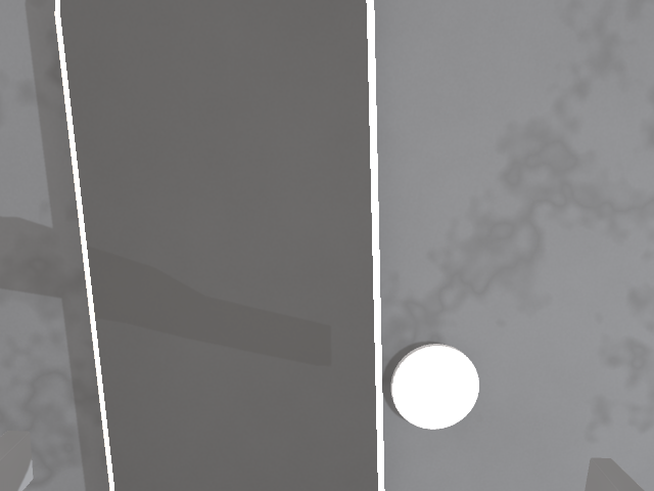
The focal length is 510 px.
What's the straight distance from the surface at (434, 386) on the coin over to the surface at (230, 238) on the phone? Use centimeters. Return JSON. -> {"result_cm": 7.1}
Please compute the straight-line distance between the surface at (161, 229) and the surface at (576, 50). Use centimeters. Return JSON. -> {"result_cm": 11.7}
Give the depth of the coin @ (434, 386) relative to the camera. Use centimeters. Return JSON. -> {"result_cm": 14.5}
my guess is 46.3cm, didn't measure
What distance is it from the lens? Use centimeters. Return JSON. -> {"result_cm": 14.5}
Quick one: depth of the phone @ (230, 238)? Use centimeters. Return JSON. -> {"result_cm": 12.9}
